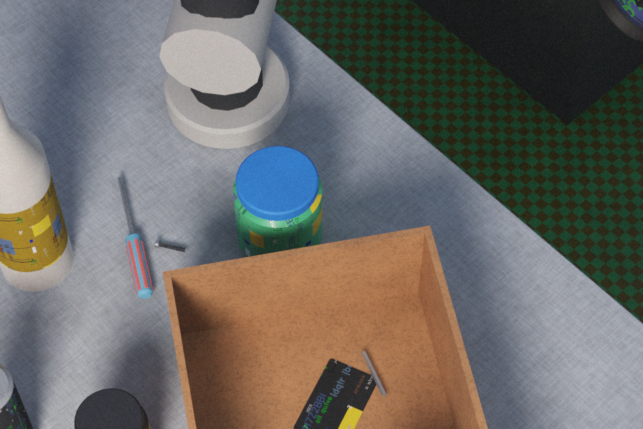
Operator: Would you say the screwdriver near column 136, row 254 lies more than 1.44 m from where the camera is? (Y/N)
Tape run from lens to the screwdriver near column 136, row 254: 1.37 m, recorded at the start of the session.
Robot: N
